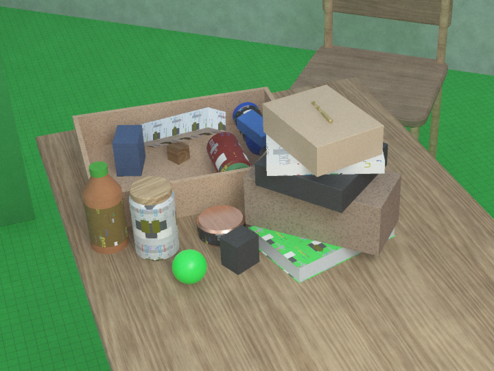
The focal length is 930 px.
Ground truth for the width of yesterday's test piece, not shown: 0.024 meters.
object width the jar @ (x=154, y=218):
0.07 meters
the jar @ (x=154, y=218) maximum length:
0.14 meters
